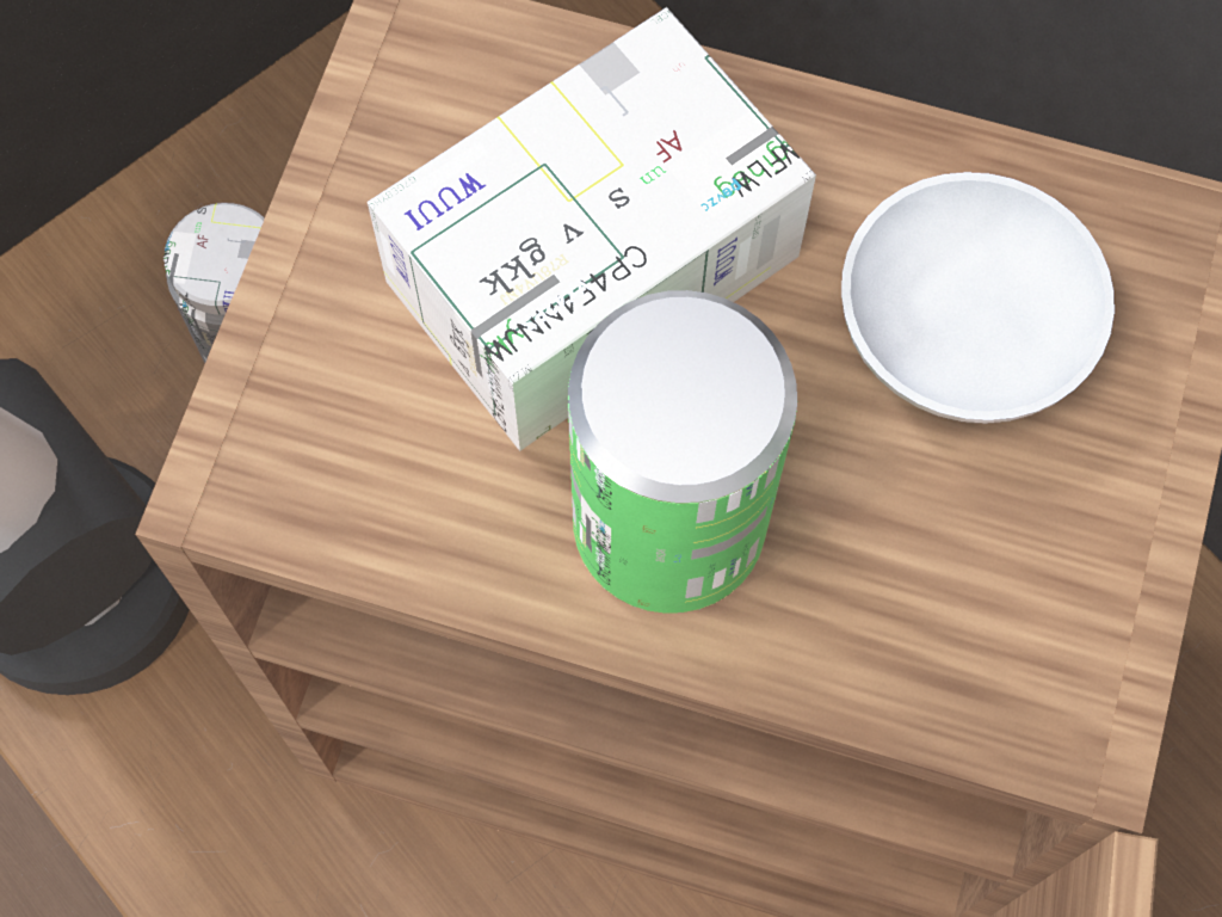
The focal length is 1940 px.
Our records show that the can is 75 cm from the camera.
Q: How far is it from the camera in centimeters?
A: 75
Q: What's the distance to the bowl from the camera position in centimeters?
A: 95
